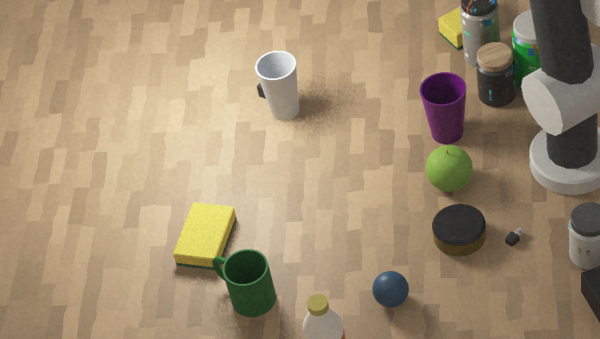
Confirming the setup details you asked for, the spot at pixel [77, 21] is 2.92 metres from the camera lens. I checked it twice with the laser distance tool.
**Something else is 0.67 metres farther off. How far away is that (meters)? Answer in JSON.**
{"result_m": 3.59}

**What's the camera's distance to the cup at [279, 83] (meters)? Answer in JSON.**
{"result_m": 2.59}

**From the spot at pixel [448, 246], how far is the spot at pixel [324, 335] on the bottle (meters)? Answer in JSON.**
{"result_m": 0.31}

